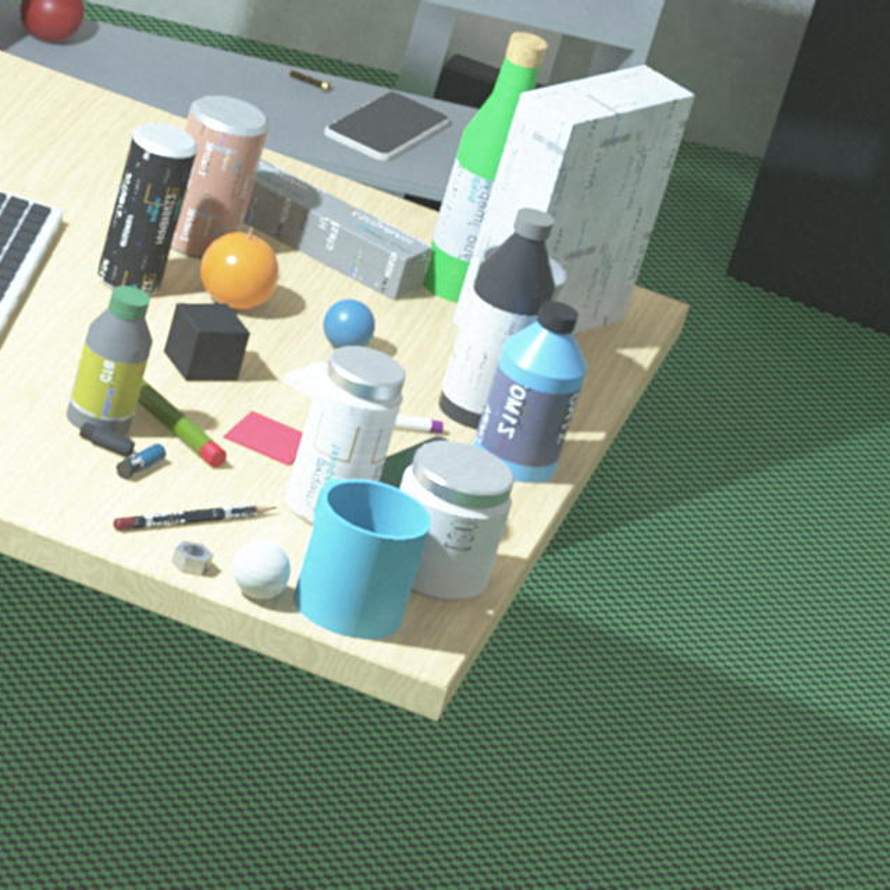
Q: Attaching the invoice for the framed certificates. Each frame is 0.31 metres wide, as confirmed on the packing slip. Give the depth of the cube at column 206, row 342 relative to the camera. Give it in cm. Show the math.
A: Physical size ≈ 6.6 cm
Edge pixels: (166, 342), (248, 342)
Size in pixels = 248 - 166 = 82 px
Focal length ≈ 5050 px
Distance from the camera = focal length * physical size / size in pixels = 5050 * 6.6 / 82 = 406.5 cm
